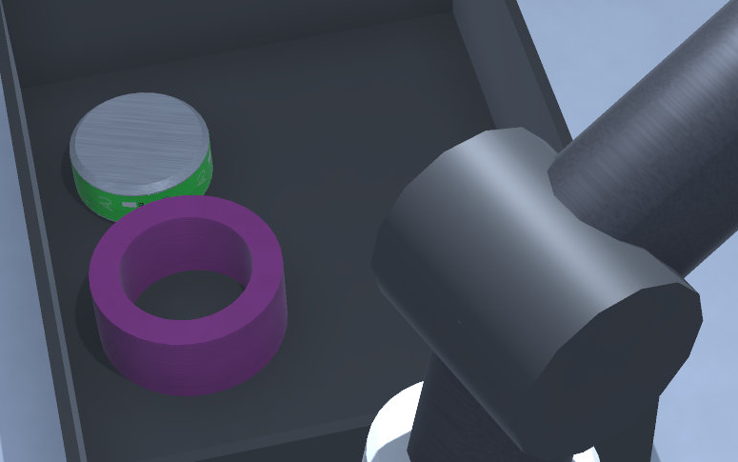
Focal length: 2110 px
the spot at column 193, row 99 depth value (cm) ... 134.9
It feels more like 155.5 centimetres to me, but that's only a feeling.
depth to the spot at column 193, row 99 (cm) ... 134.9
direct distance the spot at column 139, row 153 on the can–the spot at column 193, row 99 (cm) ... 9
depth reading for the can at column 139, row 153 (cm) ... 127.2
